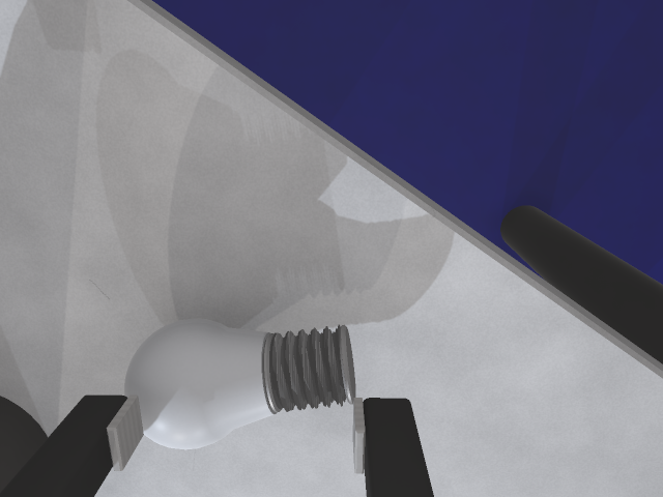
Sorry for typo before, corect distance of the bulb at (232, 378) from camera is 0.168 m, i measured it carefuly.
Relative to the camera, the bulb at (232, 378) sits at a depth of 0.168 m.
